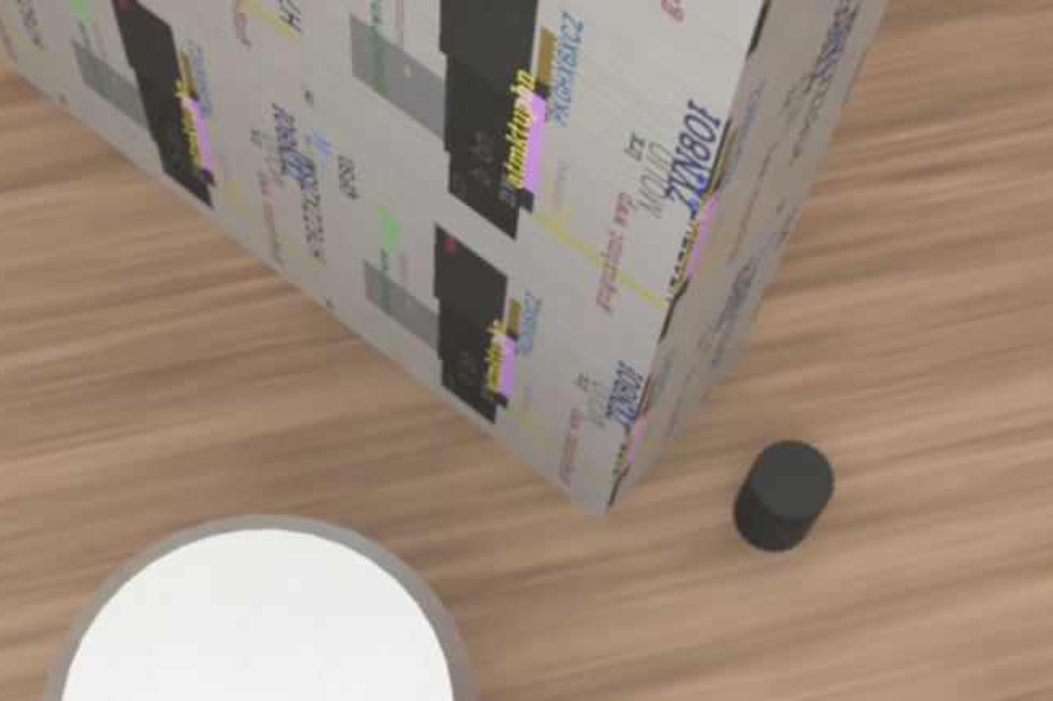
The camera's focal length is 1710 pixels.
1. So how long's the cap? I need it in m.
0.027 metres
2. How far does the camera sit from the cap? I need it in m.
0.377 metres
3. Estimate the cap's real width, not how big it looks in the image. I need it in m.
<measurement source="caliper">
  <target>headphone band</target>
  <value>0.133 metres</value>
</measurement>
0.018 metres
